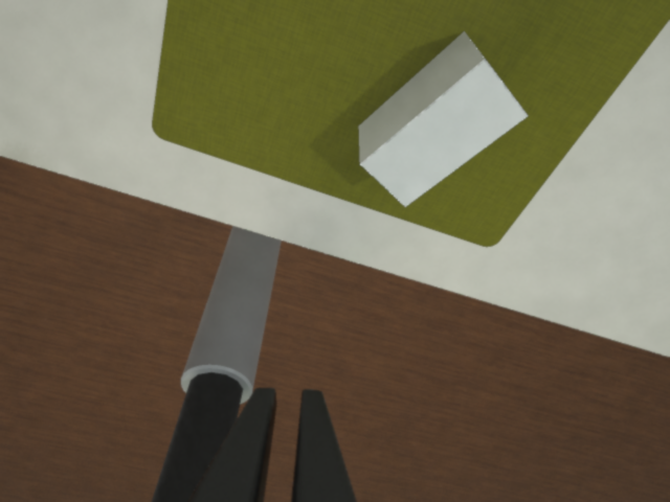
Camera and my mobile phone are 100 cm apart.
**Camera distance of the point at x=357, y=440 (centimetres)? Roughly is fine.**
approximately 209 cm

